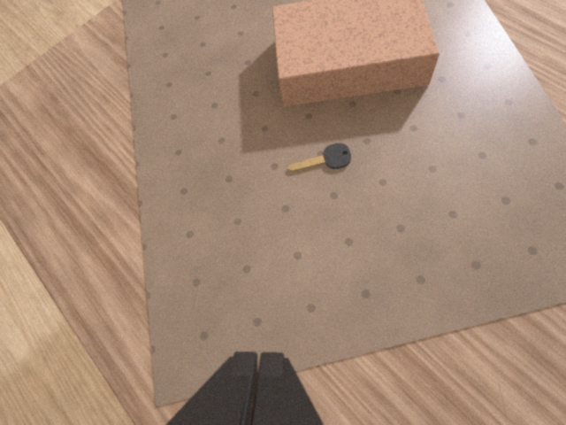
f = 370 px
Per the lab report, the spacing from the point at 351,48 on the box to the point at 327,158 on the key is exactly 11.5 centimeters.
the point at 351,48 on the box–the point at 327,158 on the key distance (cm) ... 11.5
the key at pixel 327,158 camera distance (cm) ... 38.1
